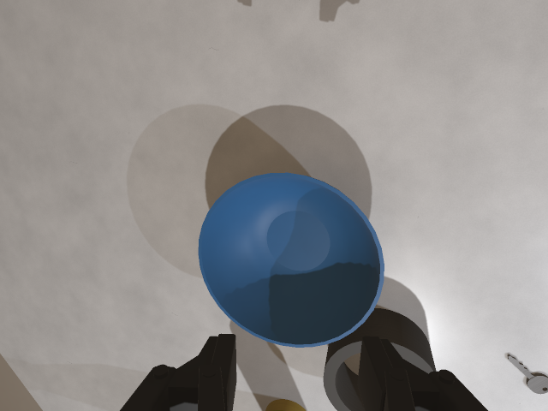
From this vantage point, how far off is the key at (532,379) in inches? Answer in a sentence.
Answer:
In camera coordinates, the key at (532,379) has a depth of 11.8 in.
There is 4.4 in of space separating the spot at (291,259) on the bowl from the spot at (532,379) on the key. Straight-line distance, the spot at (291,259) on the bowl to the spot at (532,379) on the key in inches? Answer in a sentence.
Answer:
The Euclidean distance from the spot at (291,259) on the bowl to the spot at (532,379) on the key measures 4.4 in.
